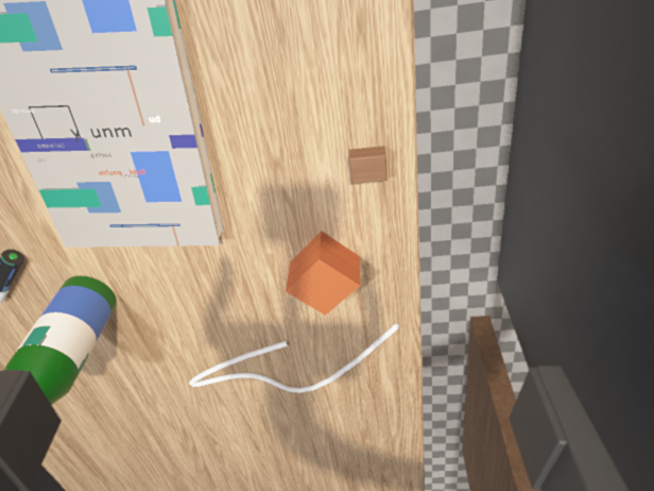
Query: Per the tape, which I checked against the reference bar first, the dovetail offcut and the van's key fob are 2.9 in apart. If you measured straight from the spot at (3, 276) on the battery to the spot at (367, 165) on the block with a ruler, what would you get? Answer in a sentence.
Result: They're about 13.7 in apart.
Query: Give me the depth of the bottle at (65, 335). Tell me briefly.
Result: 16.1 in, roughly.
